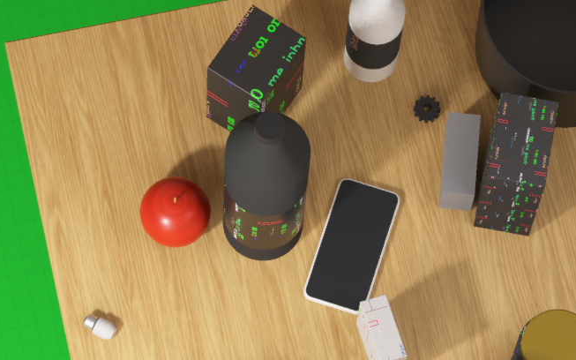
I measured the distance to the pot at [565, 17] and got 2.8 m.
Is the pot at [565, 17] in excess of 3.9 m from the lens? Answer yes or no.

No

